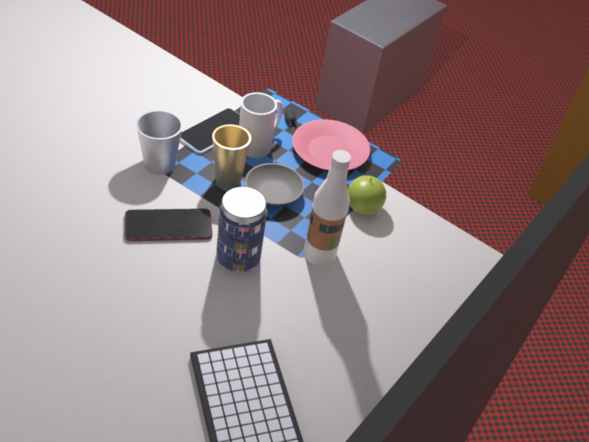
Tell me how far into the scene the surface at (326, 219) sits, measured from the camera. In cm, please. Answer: 124.5cm
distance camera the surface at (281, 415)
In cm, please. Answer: 109cm
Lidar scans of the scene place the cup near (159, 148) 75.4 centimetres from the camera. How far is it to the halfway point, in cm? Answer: 37.7cm
